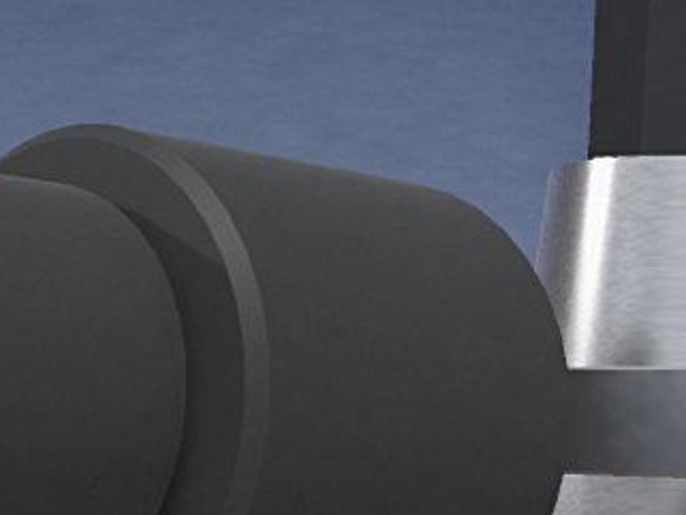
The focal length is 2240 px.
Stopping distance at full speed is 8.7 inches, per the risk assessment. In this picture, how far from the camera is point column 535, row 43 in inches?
127
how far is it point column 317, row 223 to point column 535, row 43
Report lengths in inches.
118
